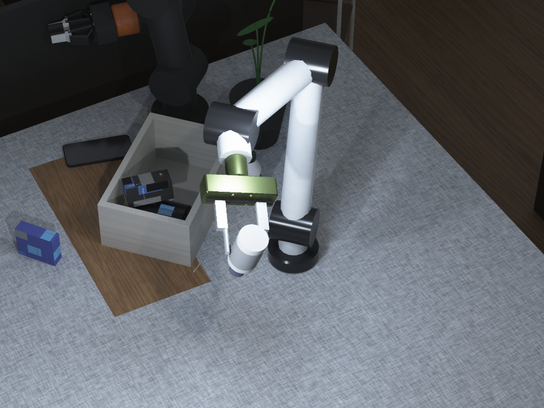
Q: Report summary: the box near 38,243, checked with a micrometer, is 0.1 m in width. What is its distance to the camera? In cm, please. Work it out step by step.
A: Physical size ≈ 10.0 cm (as stated)
Opposite edges: (15, 235), (60, 251)
Apparent size = √((60 - 15)² + (251 - 235)²) = 48 px
Focal length ≈ 1560 px
Depth = focal length × physical size / apparent size = 1560 × 10.0 / 48 = 325.0 cm
